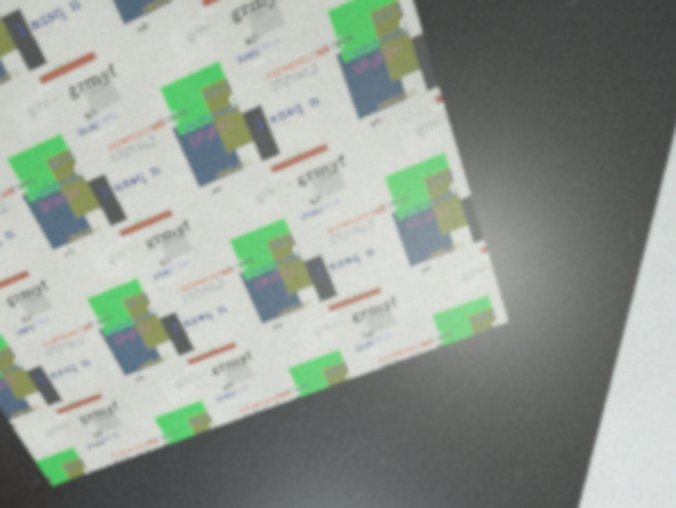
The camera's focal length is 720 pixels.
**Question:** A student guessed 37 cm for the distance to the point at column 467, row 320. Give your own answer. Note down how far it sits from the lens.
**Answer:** 30.4 cm

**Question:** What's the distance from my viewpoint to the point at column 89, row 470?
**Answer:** 30.3 cm

